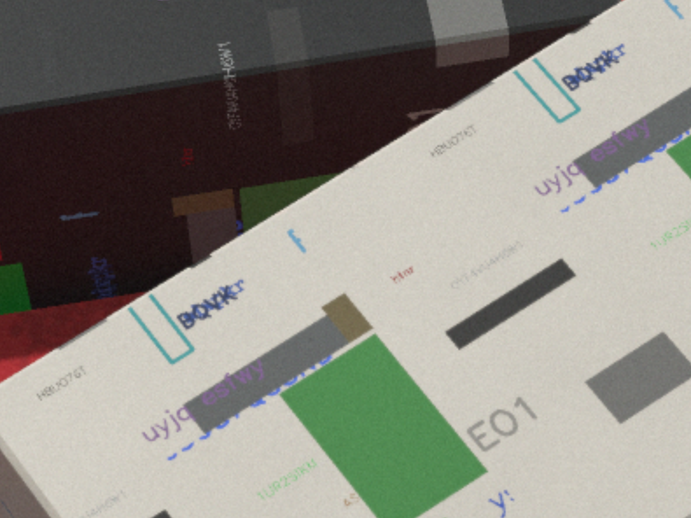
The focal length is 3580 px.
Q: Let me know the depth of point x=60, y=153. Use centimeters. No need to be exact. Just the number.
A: 59
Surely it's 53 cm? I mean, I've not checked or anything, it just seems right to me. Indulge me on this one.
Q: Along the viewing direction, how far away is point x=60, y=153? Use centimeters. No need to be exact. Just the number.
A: 59
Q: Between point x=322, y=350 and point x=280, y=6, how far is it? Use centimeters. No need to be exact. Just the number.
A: 19
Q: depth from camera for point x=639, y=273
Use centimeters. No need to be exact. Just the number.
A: 41
